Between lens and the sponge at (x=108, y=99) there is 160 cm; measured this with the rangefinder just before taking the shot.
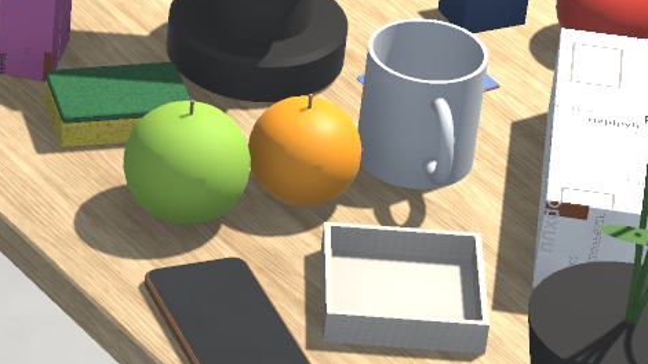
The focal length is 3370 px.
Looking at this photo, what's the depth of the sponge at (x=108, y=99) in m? 1.6 m
